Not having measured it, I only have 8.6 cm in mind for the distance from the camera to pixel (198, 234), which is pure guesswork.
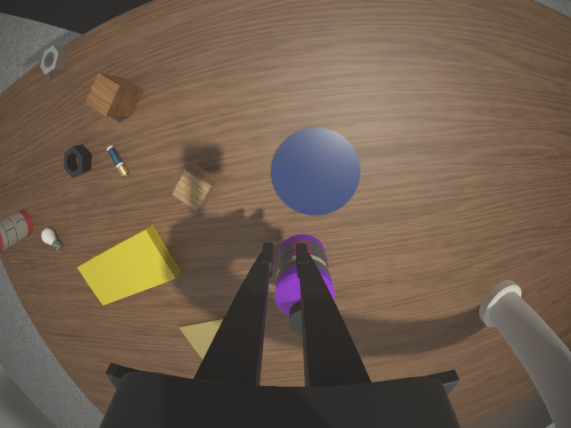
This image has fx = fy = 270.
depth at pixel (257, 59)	26.1 cm
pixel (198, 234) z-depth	32.9 cm
